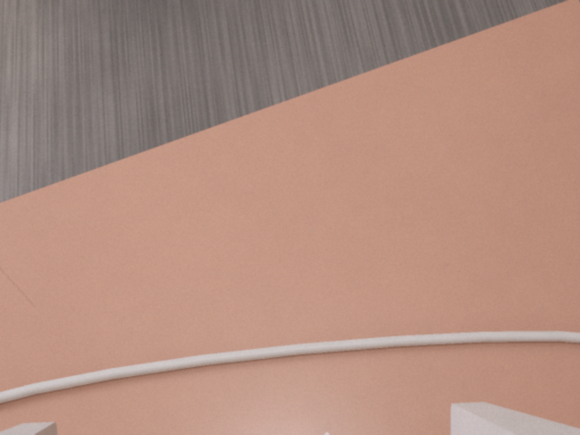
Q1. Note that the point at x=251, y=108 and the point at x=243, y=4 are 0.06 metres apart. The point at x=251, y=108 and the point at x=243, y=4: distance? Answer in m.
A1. 0.06 metres

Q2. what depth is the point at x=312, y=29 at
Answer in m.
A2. 0.35 metres

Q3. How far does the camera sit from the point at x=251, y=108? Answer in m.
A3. 0.32 metres

